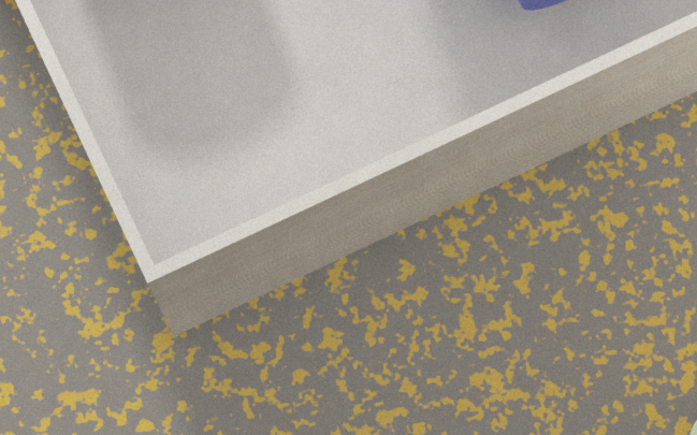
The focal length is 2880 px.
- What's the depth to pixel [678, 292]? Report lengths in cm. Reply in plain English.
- 112.6cm, roughly.
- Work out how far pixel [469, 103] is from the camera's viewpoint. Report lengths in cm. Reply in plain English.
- Depth: 113.9cm.
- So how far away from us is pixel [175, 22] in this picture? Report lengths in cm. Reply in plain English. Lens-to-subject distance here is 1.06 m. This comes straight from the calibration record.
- Depth: 106cm.
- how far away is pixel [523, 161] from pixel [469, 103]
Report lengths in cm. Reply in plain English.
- 3.6cm
